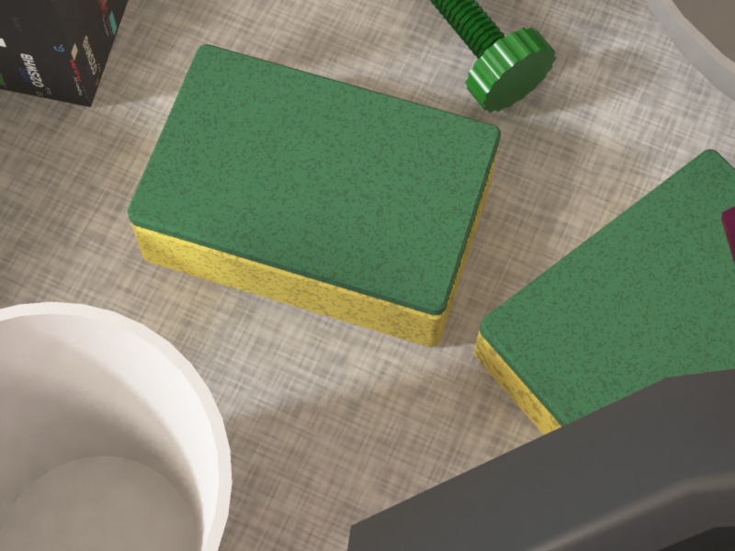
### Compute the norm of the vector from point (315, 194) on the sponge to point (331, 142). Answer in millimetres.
17 mm

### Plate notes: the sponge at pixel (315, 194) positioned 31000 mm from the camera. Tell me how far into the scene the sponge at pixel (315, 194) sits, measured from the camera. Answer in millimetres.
I think there's been a mix-up: it looks like 390 mm, not 31000 mm.

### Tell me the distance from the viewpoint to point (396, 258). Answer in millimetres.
382 mm

